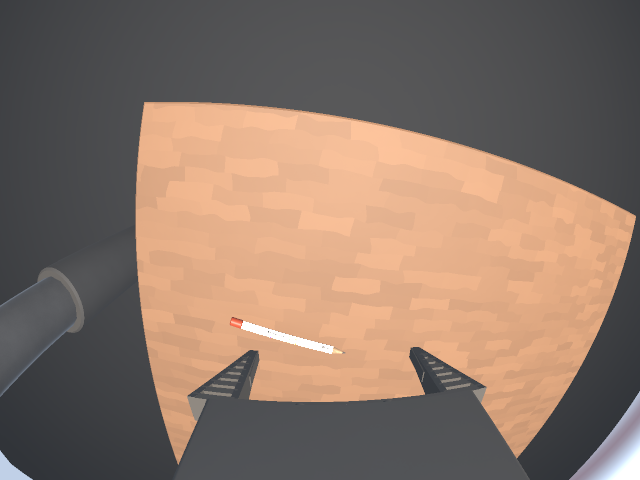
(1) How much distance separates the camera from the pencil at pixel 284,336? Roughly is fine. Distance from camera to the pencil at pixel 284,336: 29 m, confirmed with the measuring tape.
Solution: That 29 m doesn't fit this picture. I'd estimate 29 centimetres.
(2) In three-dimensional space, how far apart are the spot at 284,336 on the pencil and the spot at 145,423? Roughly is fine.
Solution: About 166 centimetres apart.
